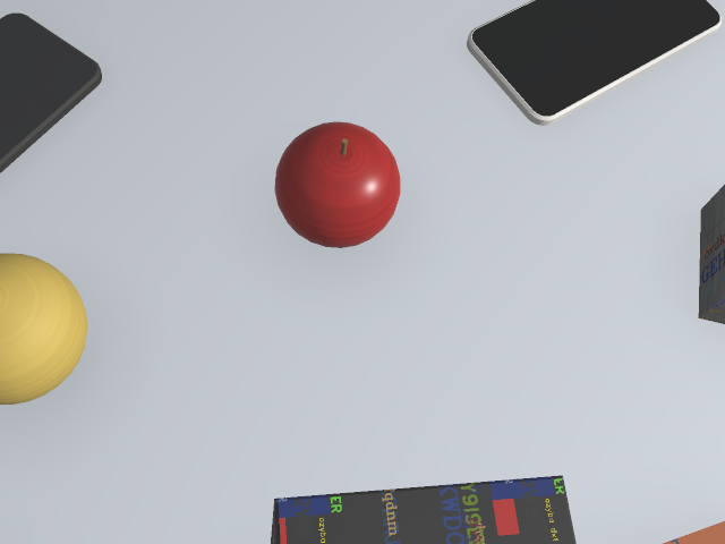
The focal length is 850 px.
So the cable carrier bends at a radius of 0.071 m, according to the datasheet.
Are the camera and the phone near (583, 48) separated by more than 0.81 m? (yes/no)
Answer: no
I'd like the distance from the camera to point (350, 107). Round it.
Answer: 0.49 m
